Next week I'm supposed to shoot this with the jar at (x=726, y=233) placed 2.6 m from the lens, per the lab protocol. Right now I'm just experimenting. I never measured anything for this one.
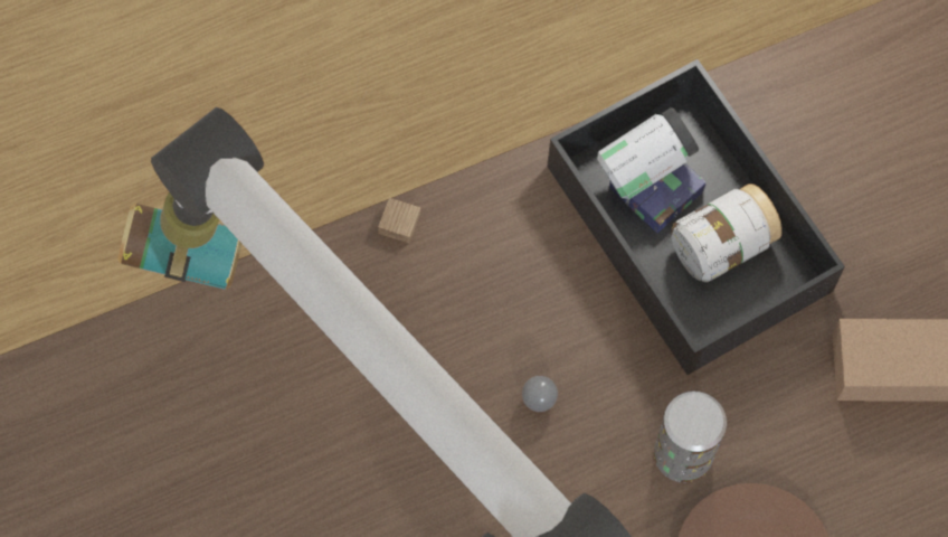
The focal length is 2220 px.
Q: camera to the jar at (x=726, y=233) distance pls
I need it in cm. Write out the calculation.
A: Physical span ≈ 7.5 cm
Edges: (710, 203), (742, 261)
Apparent span = sqrt((742 - 710)^2 + (261 - 203)^2) = 66 px
Depth = focal length * physical span / apparent span = 2220 * 7.5 / 66 = 252.3 cm
